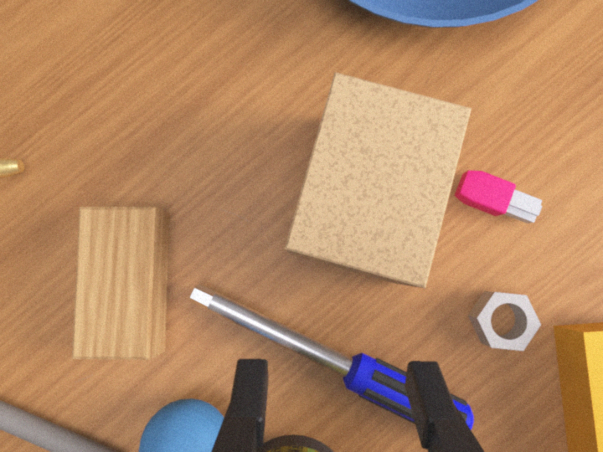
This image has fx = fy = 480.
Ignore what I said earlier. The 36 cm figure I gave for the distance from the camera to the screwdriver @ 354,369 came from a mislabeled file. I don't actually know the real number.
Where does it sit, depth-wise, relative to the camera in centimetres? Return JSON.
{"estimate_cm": 21.9}
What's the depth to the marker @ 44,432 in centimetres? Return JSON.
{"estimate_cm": 22.6}
